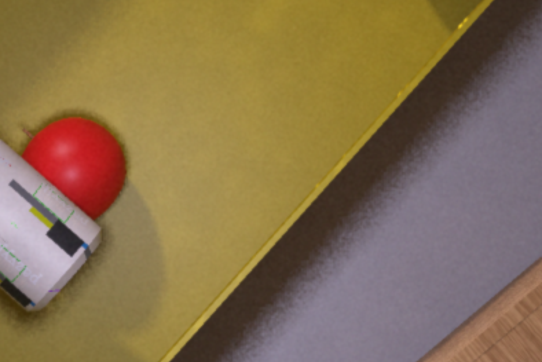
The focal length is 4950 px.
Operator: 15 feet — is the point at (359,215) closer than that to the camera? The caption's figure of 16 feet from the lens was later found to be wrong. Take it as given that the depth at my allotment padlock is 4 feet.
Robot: Yes
